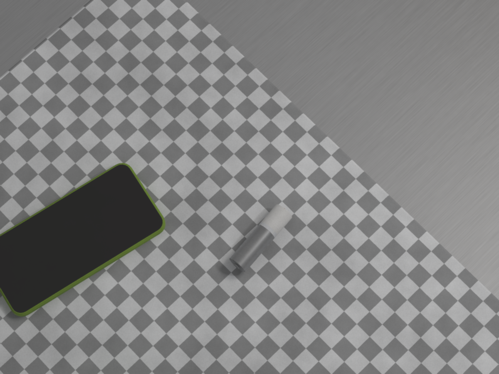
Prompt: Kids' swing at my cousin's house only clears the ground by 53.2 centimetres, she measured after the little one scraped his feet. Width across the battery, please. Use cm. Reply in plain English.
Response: In reality, the battery is 1.7 centimetres wide.

